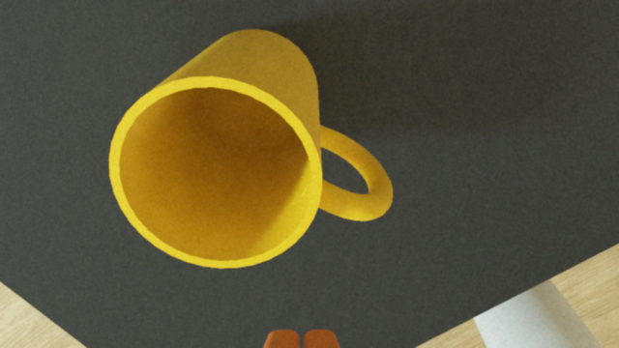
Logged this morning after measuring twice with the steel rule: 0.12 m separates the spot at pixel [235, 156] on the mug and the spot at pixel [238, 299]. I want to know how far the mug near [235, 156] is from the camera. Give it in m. roughly 0.24 m
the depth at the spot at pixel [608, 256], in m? roughly 1.077 m
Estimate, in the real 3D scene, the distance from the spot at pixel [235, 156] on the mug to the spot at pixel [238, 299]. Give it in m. 0.12 m
